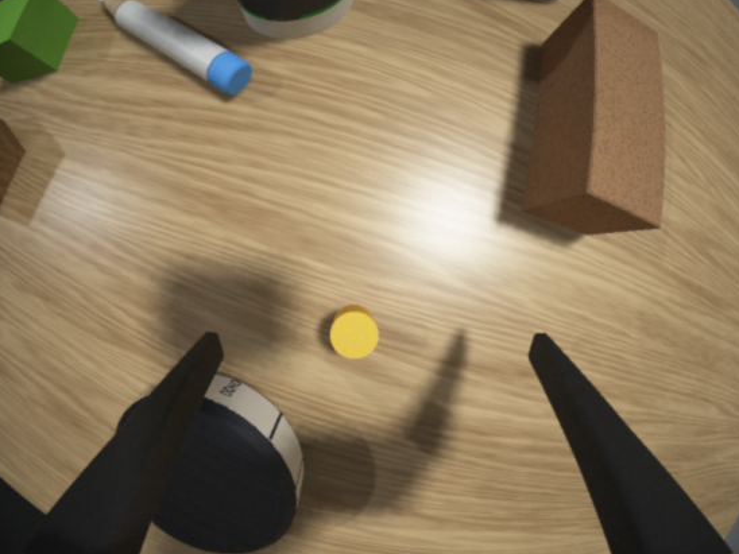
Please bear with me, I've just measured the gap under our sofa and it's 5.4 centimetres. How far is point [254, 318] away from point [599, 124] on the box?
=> Straight line: 15.6 centimetres.
